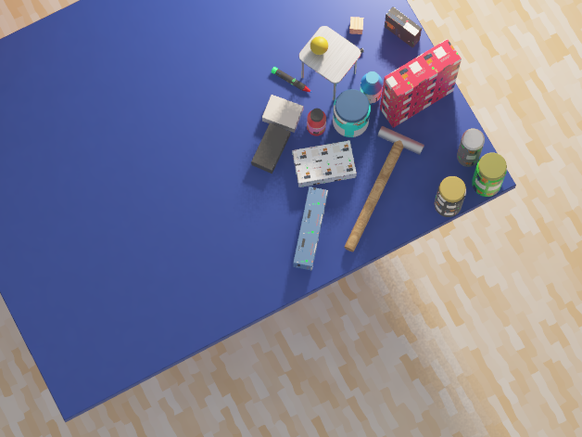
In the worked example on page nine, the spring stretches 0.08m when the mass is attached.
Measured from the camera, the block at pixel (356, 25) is 4.21m away.
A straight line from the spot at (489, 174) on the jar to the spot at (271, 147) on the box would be 0.52m long.
